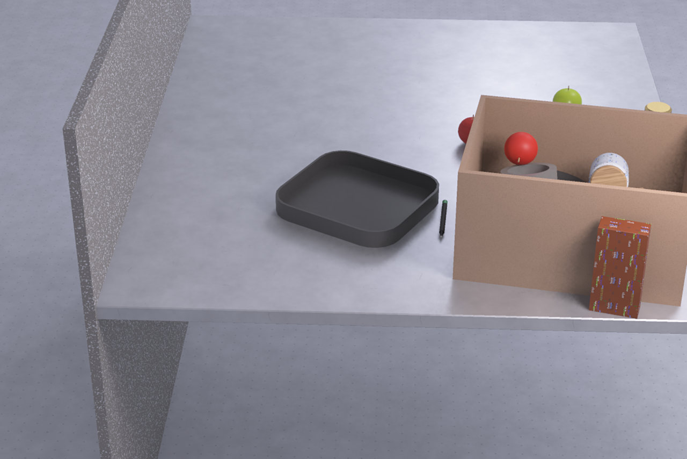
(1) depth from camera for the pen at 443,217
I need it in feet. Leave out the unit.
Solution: 9
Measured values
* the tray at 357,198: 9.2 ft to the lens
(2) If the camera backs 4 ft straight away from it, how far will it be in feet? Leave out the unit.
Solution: 13.2
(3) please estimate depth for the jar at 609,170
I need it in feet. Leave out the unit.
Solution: 8.2
